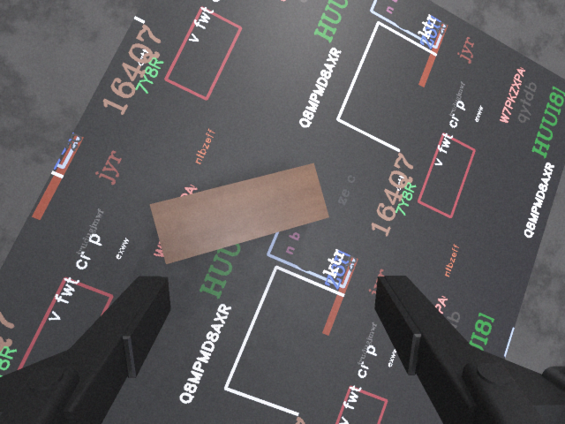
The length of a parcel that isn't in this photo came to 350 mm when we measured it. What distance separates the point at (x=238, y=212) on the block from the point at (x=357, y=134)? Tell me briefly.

Roughly 108 mm in a straight line.

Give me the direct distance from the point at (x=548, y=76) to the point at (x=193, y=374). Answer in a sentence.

I get 337 mm.

